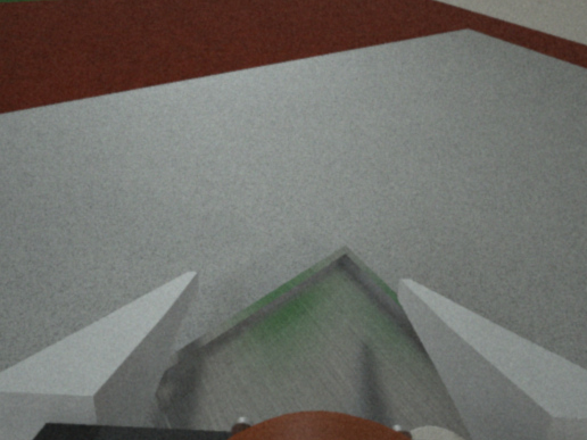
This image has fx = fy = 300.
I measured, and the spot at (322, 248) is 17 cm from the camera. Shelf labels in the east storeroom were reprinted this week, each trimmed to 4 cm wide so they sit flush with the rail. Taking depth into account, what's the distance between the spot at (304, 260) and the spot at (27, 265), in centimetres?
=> It comes to 13.8 cm.
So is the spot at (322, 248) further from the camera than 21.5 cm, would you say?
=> No
